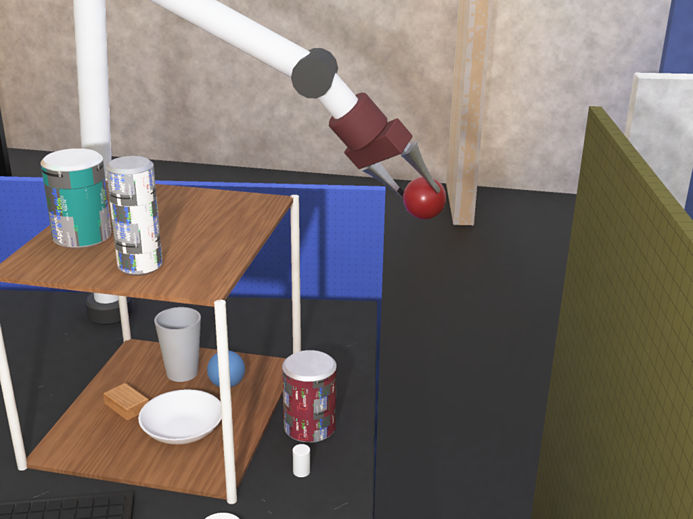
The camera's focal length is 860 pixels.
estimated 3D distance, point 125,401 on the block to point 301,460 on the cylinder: 28.9 centimetres
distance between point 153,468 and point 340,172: 297.8 centimetres
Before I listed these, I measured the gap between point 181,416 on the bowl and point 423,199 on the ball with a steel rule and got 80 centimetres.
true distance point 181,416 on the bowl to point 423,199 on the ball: 80 centimetres
